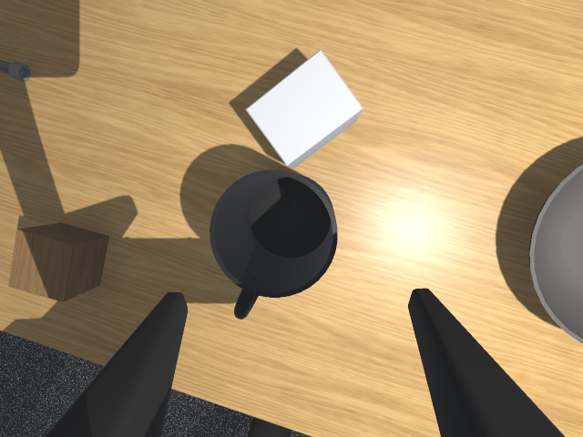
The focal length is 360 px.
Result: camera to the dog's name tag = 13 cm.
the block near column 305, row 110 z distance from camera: 25.7 cm
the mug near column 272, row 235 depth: 32.1 cm
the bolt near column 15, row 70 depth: 31.7 cm
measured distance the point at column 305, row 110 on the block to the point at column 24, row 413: 172.7 cm
